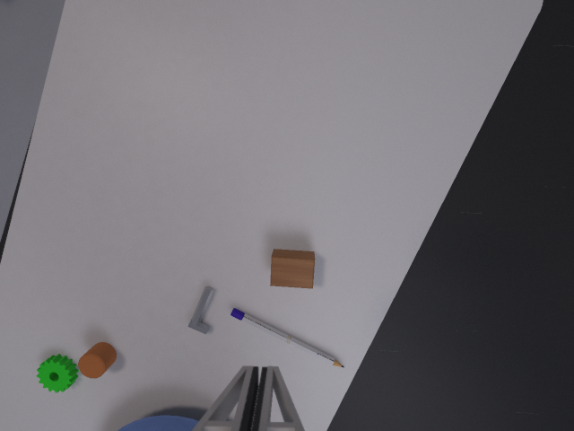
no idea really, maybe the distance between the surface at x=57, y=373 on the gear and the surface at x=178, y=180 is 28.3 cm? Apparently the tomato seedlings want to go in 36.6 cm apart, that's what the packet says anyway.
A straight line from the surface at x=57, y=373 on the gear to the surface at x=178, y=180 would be 24.6 cm long.
